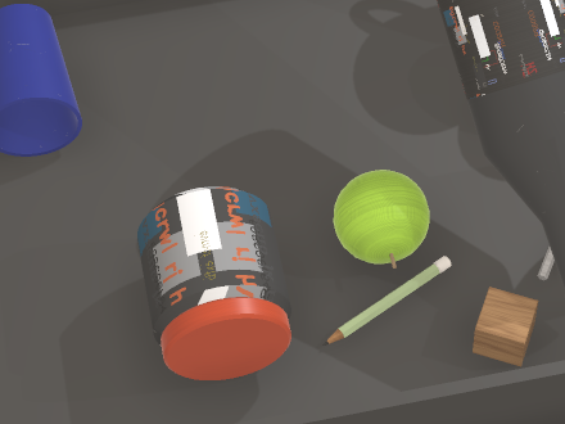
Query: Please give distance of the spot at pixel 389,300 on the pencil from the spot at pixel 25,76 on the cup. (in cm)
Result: 28.5 centimeters
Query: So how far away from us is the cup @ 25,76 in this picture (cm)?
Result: 117.5 centimeters
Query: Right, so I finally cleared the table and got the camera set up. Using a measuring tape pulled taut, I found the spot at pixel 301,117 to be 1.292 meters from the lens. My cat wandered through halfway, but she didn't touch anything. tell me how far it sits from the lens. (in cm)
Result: 129.2 centimeters
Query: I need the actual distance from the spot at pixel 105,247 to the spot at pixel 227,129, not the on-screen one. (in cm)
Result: 13 centimeters
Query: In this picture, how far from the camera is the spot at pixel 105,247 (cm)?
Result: 123.8 centimeters
